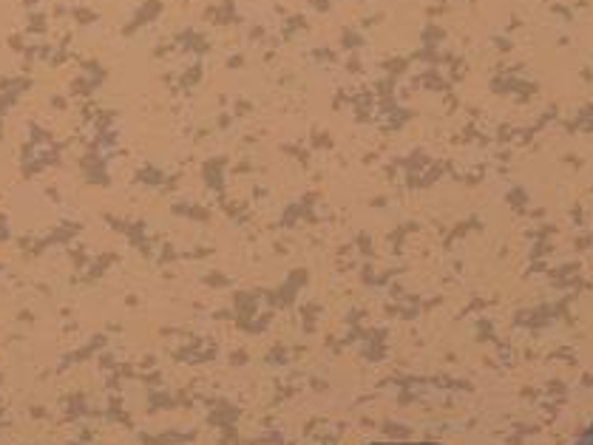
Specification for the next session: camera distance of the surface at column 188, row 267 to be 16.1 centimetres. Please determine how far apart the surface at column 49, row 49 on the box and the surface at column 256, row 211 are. ~3.7 centimetres
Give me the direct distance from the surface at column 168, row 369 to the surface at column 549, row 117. ~6.2 centimetres
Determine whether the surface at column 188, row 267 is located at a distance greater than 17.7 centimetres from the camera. yep
